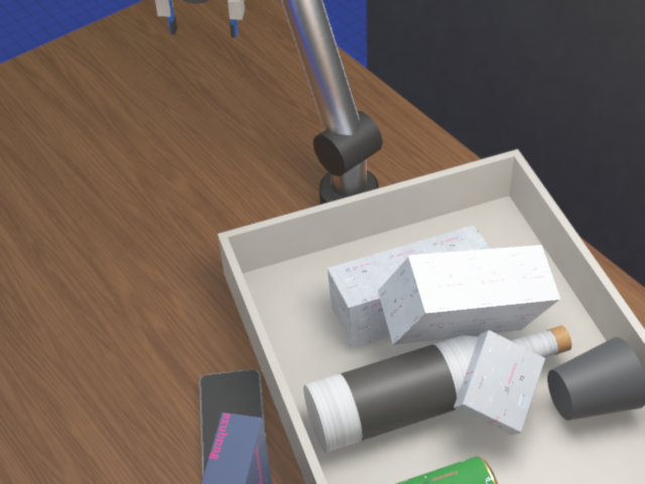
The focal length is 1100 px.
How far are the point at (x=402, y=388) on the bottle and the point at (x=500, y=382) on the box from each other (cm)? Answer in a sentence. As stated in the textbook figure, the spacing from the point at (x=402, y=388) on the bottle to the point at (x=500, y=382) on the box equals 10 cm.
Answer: The Euclidean distance from the point at (x=402, y=388) on the bottle to the point at (x=500, y=382) on the box measures 10 cm.
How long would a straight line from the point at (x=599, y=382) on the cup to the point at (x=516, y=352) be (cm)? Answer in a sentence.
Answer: The direct distance between the point at (x=599, y=382) on the cup and the point at (x=516, y=352) works out to 8.9 cm.
